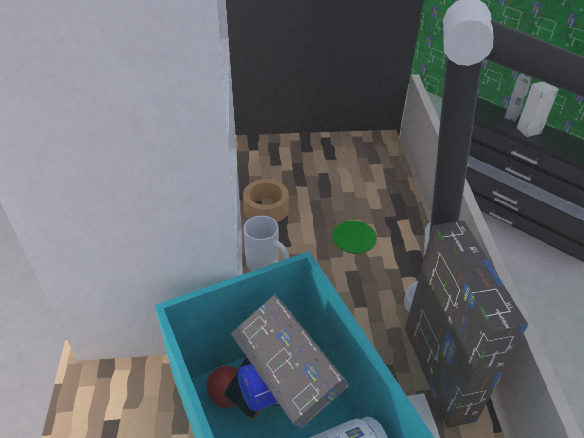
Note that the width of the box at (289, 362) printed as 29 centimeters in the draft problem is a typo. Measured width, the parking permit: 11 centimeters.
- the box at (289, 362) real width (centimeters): 9
